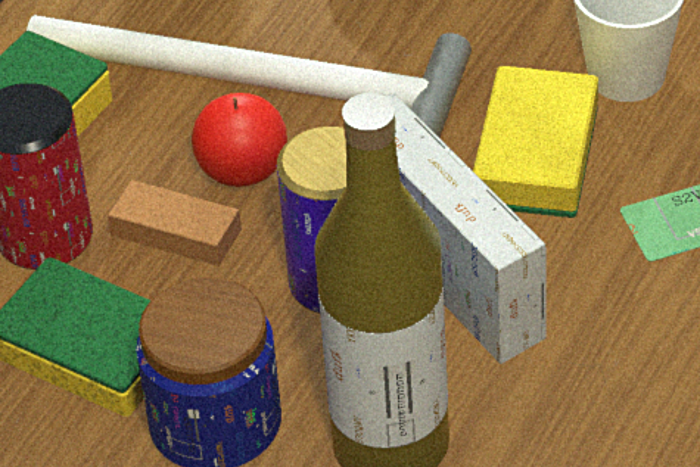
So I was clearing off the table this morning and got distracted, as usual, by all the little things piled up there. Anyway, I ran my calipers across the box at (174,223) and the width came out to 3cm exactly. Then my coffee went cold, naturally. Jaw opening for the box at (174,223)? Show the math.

Real size = 3.0 cm (from the question)
Answer: 3.0 cm
